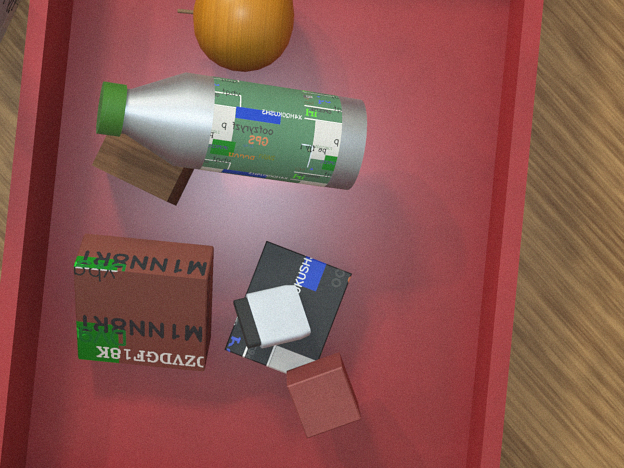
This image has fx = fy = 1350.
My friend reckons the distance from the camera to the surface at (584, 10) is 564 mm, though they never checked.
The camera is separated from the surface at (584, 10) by 868 mm.
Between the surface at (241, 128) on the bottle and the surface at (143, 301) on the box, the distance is 124 mm.
